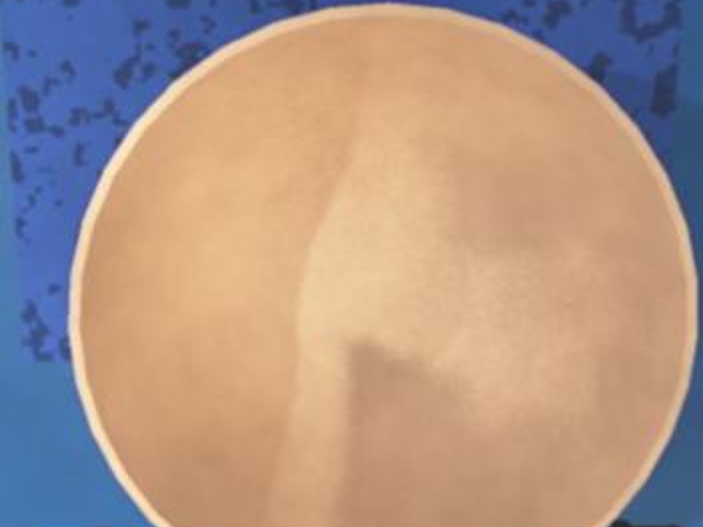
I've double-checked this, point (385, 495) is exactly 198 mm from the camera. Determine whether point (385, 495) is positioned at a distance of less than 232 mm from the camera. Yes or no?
yes
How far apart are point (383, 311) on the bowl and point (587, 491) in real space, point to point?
76 mm
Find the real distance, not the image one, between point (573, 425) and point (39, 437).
164 mm
